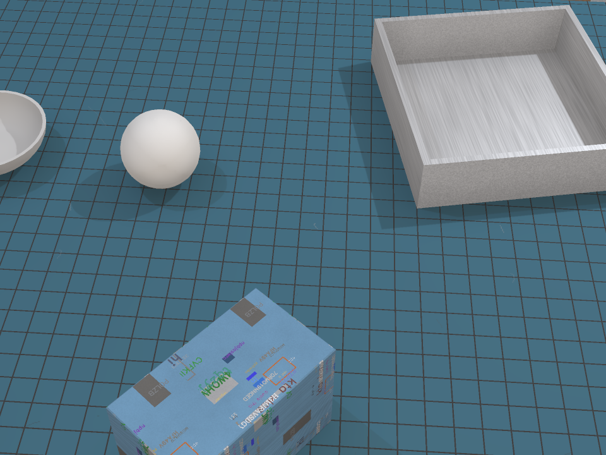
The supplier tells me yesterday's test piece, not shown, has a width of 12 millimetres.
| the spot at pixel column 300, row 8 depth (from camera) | 942 millimetres. |
